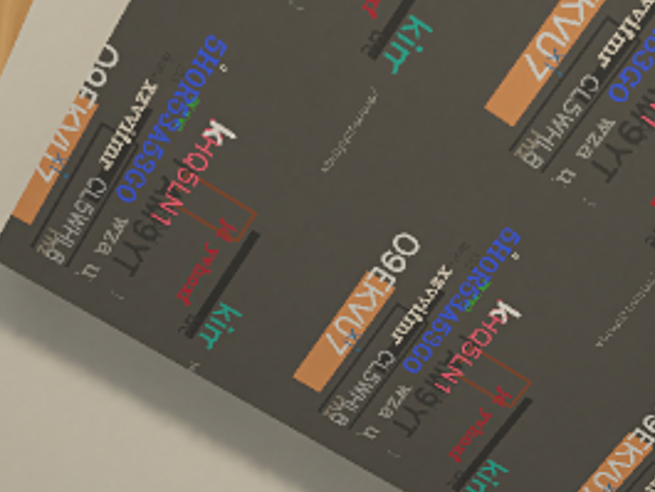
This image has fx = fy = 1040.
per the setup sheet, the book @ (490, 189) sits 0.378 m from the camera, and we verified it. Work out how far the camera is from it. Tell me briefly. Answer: No need to estimate: it's 0.378 m.
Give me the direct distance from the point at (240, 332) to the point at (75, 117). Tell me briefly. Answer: 0.1 m
